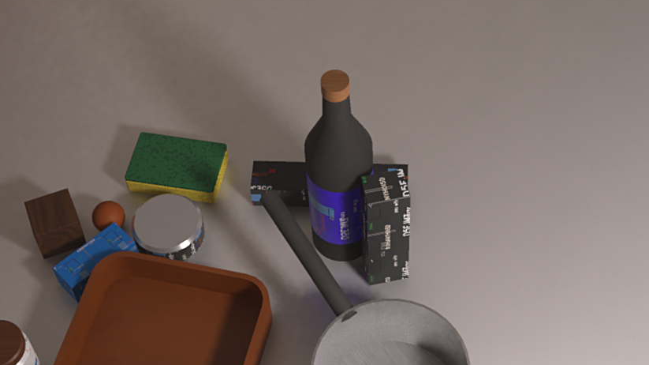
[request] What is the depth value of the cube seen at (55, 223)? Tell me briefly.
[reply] The camera sees the cube seen at (55, 223) at a depth of 146 centimeters.
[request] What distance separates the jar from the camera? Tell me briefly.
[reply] The distance from the camera to the jar is 130 centimeters.
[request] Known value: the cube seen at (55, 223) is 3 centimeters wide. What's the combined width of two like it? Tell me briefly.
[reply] Going by the figure you gave, it's 6 centimeters.
